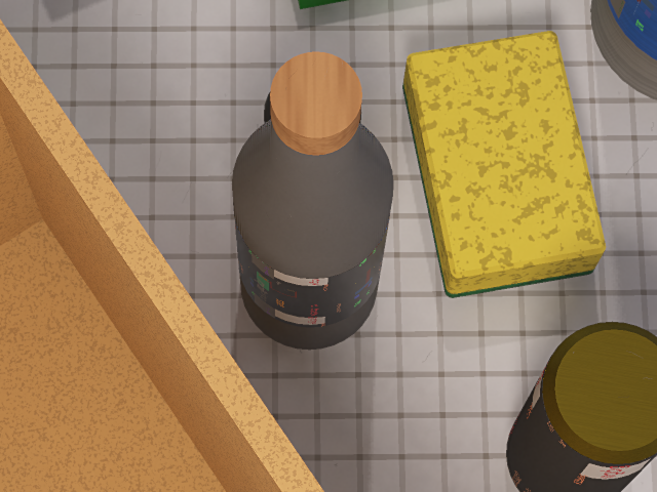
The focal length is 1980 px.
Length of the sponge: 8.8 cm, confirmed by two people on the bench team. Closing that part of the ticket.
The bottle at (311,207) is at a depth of 57.3 cm.
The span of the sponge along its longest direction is 8.8 cm.
